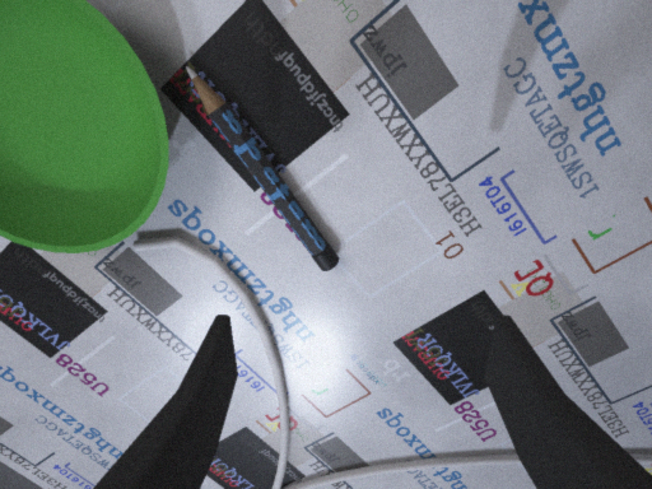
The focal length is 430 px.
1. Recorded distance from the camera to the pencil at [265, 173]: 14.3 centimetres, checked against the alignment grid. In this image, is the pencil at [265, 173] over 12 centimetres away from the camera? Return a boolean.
true
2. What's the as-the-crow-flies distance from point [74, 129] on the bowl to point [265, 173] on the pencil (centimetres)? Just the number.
6.6
